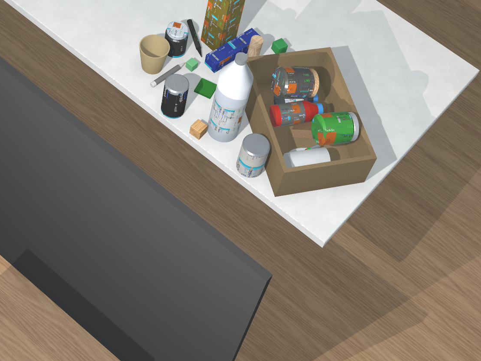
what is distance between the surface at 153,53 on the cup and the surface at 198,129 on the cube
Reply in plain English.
Straight-line distance, the surface at 153,53 on the cup to the surface at 198,129 on the cube: 0.29 meters.
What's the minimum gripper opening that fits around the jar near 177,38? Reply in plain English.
For the jar near 177,38, the width is 0.06 meters.
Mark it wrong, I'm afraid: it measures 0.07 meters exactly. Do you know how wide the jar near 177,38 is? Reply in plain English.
Width-wise, the jar near 177,38 comes in at 0.07 meters.
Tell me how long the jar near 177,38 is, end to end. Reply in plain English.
The overall length of the jar near 177,38 works out to 0.11 meters.
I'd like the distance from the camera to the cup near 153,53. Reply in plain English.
The depth at the cup near 153,53 is 2.8 meters.
